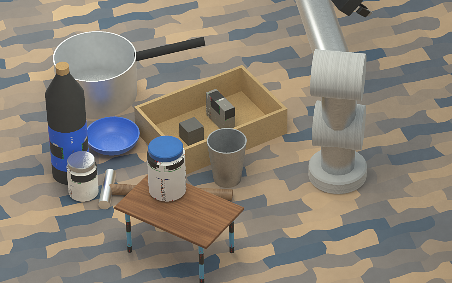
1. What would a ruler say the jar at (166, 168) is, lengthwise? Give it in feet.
0.5
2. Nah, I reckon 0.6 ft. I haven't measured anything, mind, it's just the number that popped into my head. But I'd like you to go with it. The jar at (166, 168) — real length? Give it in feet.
0.5
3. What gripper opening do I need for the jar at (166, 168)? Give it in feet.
0.3
